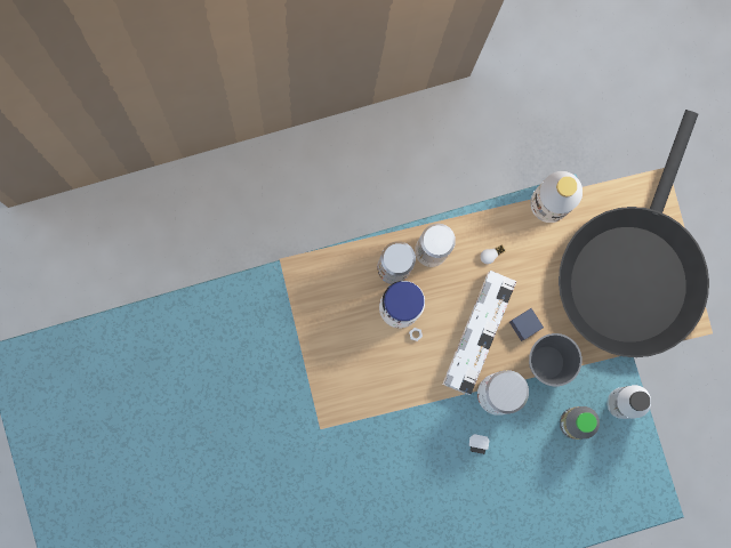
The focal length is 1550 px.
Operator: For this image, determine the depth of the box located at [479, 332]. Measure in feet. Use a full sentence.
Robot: Along the camera's viewing axis, the box located at [479, 332] is 8 feet out.
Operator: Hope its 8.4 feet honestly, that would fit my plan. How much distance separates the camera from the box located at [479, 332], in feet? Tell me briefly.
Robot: The box located at [479, 332] sits 8 feet from the camera.
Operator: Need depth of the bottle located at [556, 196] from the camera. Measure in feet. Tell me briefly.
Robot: The depth of the bottle located at [556, 196] is 7.7 feet.
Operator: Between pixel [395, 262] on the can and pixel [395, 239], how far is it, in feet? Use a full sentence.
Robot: Between pixel [395, 262] on the can and pixel [395, 239], the distance is 0.5 feet.
